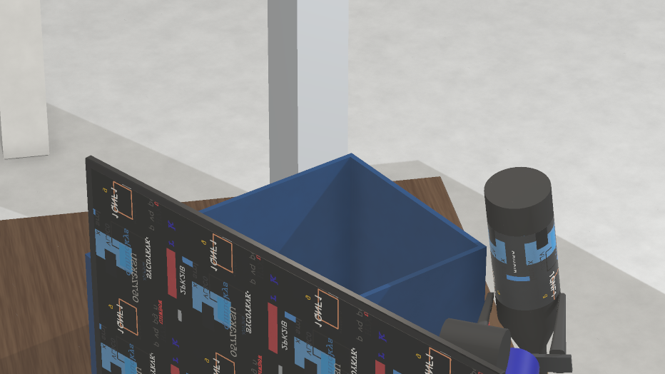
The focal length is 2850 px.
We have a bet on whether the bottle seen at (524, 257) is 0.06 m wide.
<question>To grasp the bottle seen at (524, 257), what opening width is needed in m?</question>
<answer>0.07</answer>
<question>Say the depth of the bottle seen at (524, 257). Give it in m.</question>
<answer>3.22</answer>
